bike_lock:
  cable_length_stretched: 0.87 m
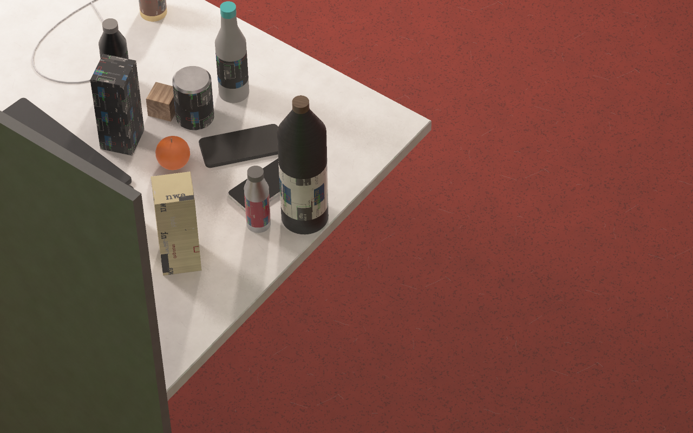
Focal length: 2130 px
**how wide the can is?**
0.07 m

